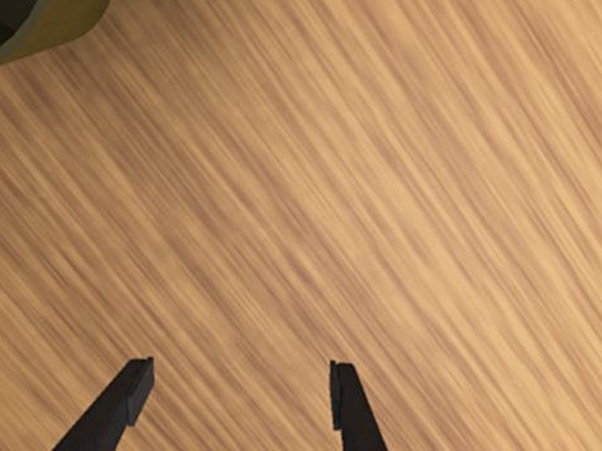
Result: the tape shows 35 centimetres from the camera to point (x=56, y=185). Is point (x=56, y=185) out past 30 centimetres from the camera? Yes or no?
Yes.
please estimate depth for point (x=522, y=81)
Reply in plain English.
The depth is 34 centimetres.
